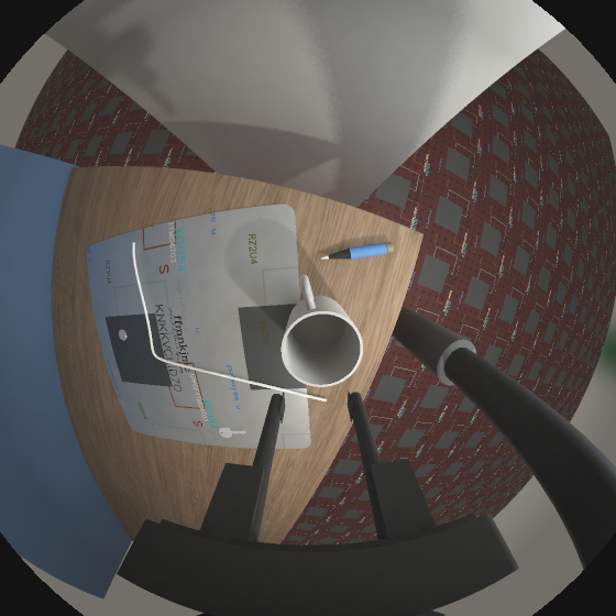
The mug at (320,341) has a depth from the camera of 35.7 centimeters.
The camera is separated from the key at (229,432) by 39.6 centimeters.
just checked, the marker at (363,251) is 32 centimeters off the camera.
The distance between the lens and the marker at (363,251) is 32 centimeters.
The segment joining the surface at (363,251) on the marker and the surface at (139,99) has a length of 75.2 centimeters.
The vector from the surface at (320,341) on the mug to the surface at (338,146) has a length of 55.6 centimeters.
